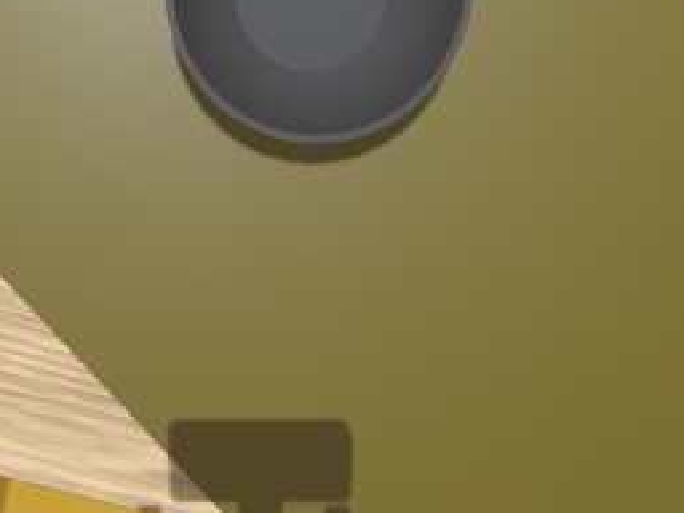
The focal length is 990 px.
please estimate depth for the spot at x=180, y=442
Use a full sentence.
The distance from the camera to the spot at x=180, y=442 is 0.419 m.
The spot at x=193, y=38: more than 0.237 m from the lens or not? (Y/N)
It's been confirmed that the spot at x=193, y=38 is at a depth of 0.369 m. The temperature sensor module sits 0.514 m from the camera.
Y.
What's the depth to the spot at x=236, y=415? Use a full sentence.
Seen from the camera, the spot at x=236, y=415 lies at a depth of 0.42 m.
